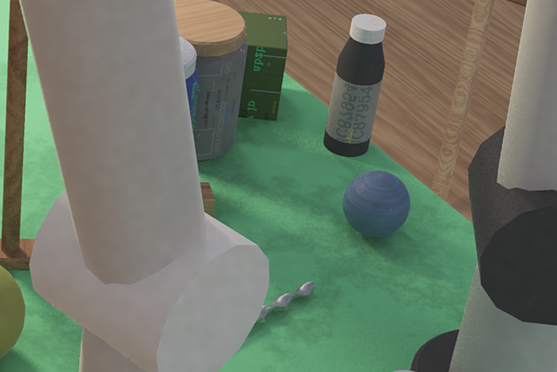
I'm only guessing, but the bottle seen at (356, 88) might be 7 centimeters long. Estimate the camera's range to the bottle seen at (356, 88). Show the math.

True span: about 13.3 cm
Opposite edges: (343, 156), (370, 15)
Apparent span = sqrt((370 - 343)^2 + (156 - 15)^2) = 144 px
Focal length: about 1570 px
Distance = focal length * true span / apparent span = 1570 * 13.3 / 144 = 145.0 cm
